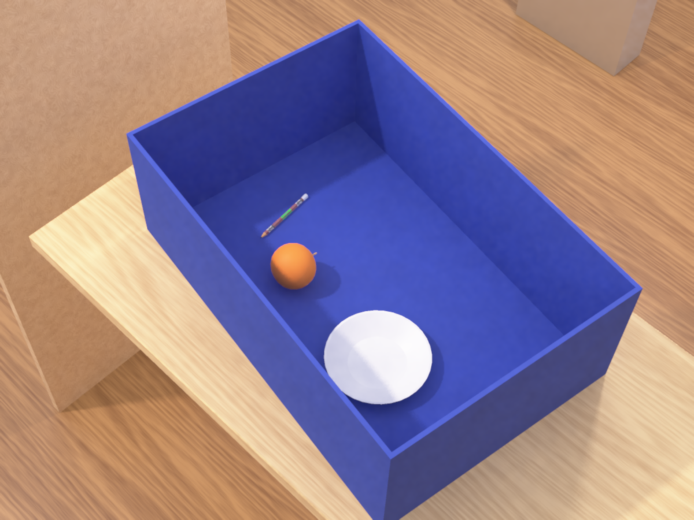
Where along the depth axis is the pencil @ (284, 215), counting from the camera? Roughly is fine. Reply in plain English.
Approximately 1.7 meters.

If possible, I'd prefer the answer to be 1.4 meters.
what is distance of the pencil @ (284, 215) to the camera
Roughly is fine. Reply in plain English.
Roughly 1.7 meters from the viewpoint.

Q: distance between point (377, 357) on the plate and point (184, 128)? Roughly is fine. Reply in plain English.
It comes to 0.4 meters.

